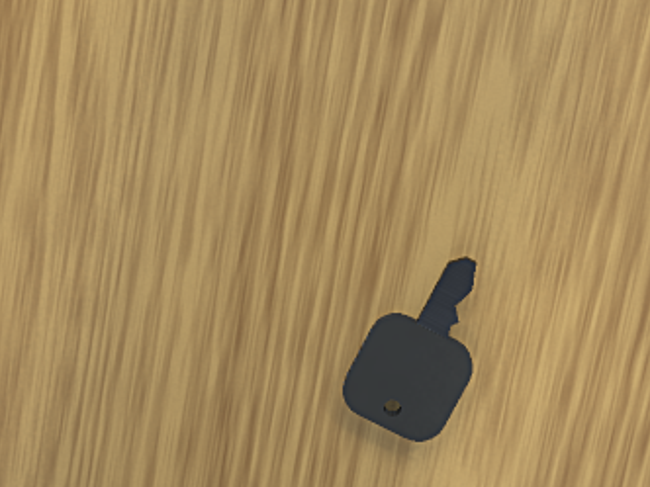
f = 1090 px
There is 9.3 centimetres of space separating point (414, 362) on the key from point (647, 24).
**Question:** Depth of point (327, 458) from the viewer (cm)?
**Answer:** 26.1 centimetres.

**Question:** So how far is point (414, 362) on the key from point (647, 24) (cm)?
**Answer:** 9.3 centimetres.

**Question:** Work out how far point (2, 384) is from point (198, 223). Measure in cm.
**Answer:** 6 centimetres.

